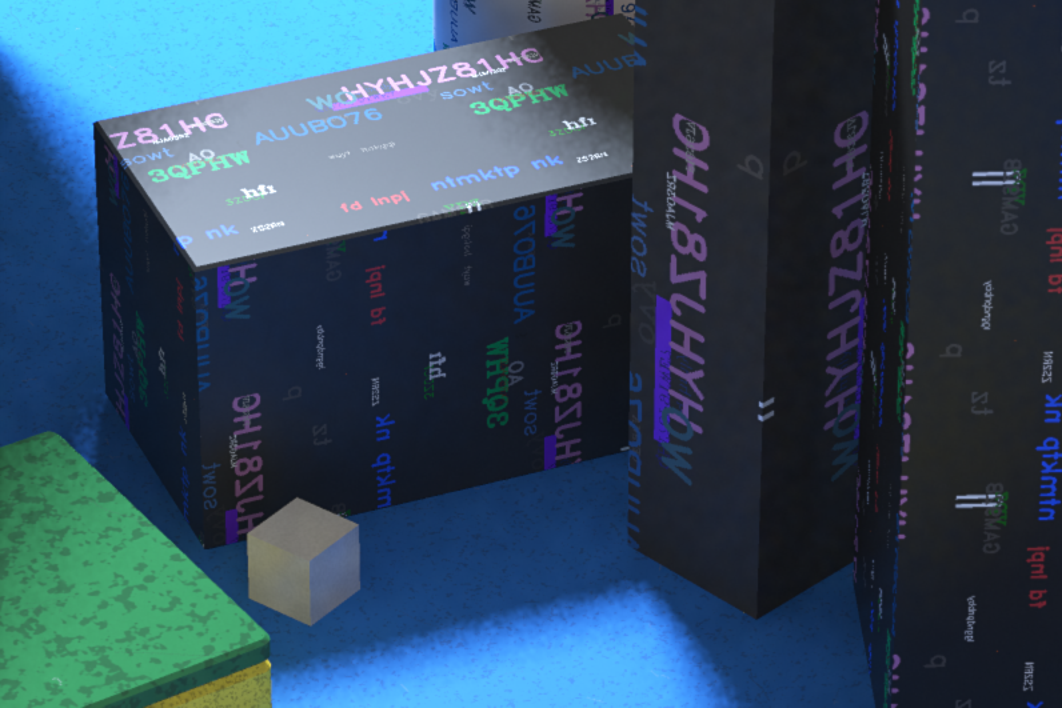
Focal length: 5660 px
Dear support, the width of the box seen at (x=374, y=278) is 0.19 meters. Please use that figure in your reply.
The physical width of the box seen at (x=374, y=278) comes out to 0.19 meters.
